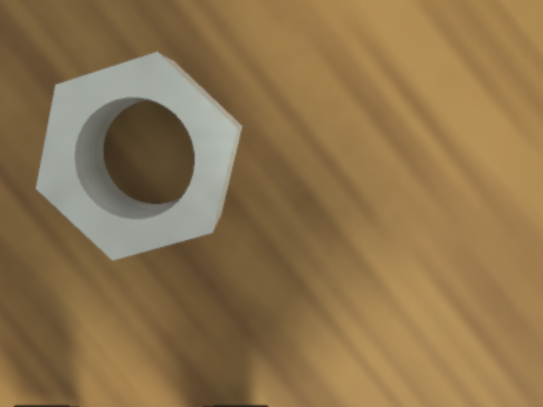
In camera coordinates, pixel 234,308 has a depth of 3.7 inches.
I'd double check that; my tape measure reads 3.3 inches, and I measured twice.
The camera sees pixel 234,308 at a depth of 3.3 inches.
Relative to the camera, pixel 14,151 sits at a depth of 3.2 inches.
